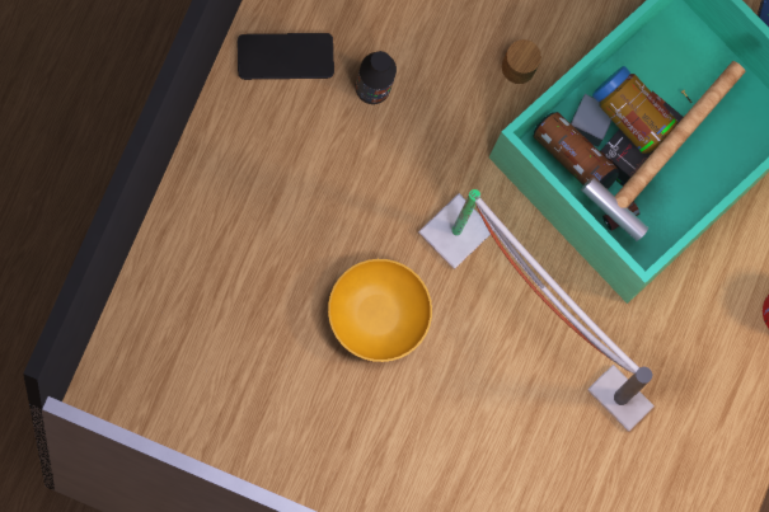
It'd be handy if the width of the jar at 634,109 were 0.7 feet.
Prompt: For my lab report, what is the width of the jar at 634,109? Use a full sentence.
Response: Edge to edge, the jar at 634,109 spans 0.2 feet.

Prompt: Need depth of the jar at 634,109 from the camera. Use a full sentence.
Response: The camera sees the jar at 634,109 at a depth of 15.5 feet.

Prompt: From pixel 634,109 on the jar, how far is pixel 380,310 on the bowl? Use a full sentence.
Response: Between pixel 634,109 on the jar and pixel 380,310 on the bowl, the distance is 1.6 feet.

